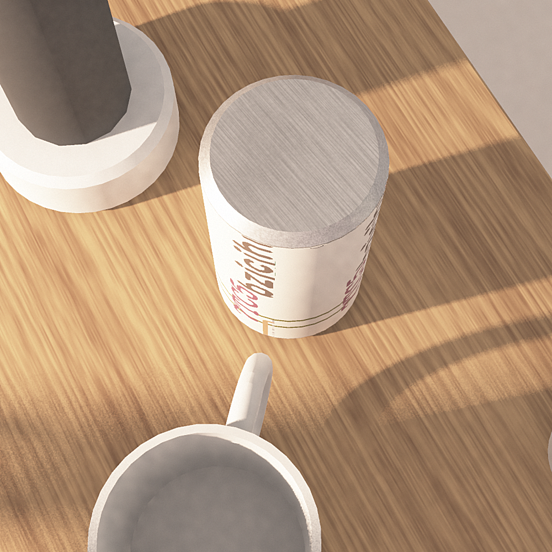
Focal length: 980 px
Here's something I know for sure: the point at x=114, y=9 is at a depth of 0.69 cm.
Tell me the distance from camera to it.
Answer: I think there's been a mix-up: it looks like 49.6 cm, not 0.69 cm.
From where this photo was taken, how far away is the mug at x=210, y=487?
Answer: approx. 41.4 cm
